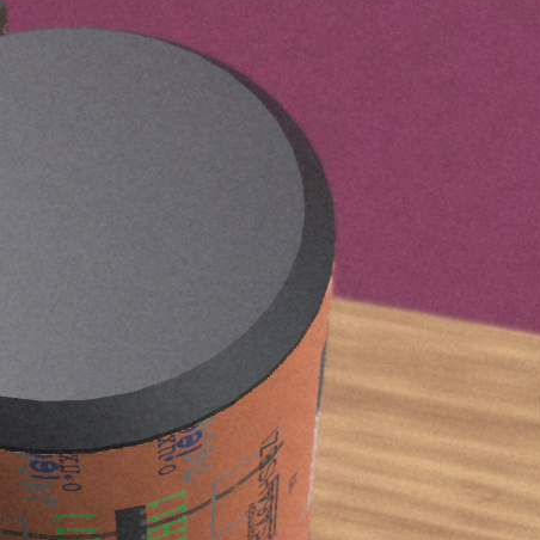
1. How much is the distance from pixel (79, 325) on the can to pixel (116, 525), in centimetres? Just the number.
2.6
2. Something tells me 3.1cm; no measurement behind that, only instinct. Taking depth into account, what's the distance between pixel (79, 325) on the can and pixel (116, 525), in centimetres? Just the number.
2.6
